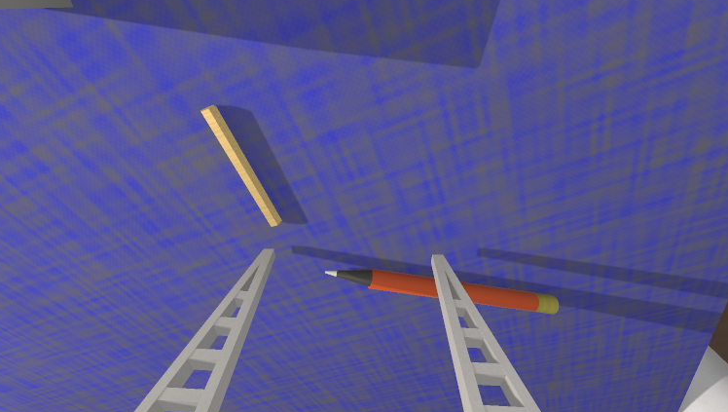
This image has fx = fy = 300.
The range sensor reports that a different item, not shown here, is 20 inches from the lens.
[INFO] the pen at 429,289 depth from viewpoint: 6 inches
